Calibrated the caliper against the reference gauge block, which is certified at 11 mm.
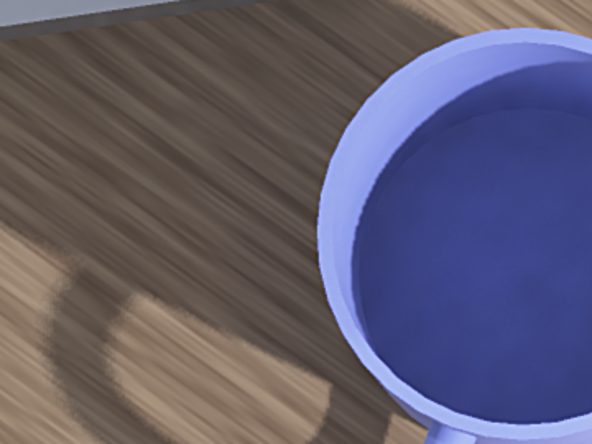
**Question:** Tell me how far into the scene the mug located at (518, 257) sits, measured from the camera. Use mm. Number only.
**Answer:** 752

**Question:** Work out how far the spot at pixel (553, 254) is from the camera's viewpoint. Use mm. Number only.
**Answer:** 752

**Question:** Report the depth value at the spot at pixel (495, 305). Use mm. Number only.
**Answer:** 751

